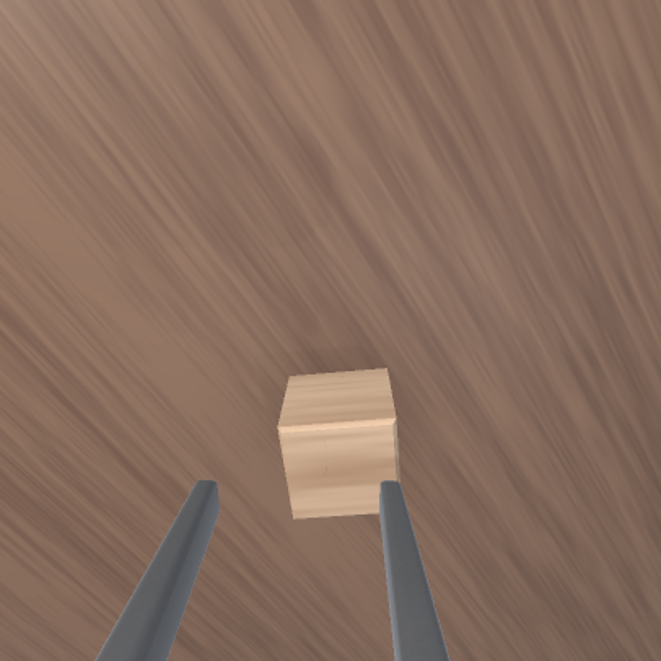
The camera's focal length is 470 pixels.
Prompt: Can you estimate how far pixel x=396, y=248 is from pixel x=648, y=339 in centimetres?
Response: They're about 9.3 centimeters apart.

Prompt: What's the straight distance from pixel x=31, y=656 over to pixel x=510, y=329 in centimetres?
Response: The distance is about 26.8 centimeters.

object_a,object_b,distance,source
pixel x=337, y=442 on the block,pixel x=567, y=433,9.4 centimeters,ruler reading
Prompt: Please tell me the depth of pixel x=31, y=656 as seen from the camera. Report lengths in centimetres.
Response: That's 22.9 centimeters.

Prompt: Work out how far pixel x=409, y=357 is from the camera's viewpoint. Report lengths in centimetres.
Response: That's 16.4 centimeters.

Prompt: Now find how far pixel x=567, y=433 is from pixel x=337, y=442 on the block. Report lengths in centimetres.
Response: The answer is 9.4 centimeters.

